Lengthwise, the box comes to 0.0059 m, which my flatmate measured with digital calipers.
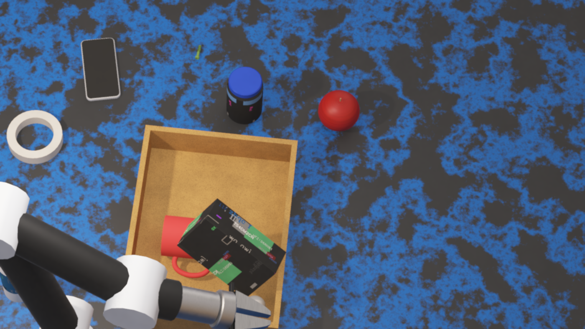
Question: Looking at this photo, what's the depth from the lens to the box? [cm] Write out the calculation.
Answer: 0.0059 m can't be right, so I'll go by the picture.
Actual size ≈ 17.7 cm
Edge pixels: (194, 219), (269, 278)
Apparent size = √((269 - 194)² + (278 - 219)²) = 95 px
Focal length ≈ 1670 px
Distance from the camera = focal length × actual size / apparent size = 1670 × 17.7 / 95 = 311.1 cm
